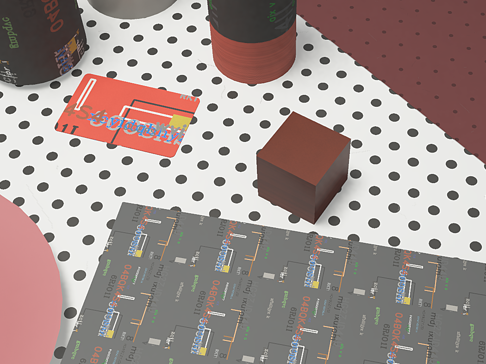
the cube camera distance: 50.8 cm.
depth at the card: 58.4 cm.
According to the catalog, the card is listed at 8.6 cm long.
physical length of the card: 8.6 cm.
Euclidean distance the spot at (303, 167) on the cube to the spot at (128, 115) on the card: 14.6 cm.
